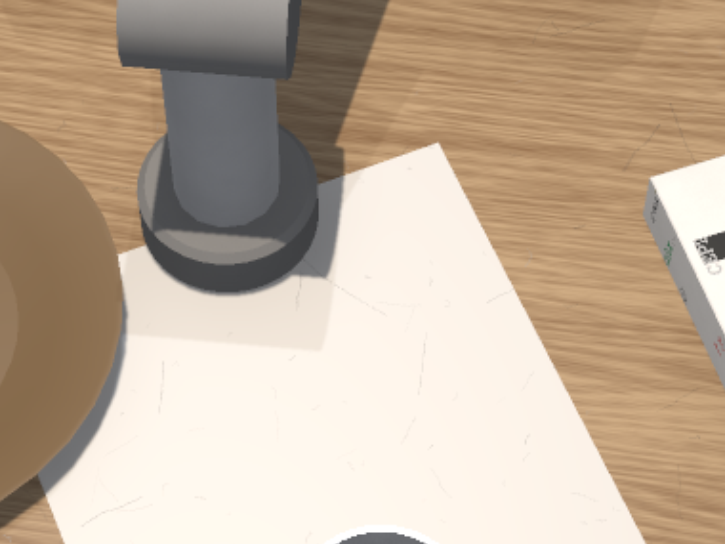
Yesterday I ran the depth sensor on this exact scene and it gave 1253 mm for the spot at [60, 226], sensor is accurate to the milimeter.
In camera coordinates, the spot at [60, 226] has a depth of 1253 mm.
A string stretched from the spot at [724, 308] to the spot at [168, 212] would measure 272 mm.
